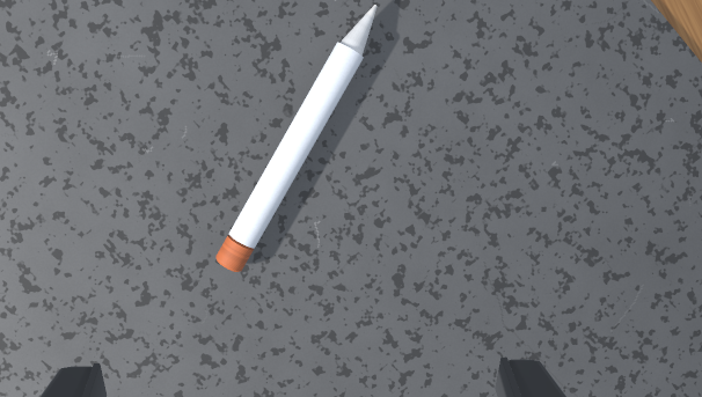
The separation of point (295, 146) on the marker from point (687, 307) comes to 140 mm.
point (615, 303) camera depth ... 232 mm
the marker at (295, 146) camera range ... 205 mm
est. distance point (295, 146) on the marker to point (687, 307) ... 140 mm
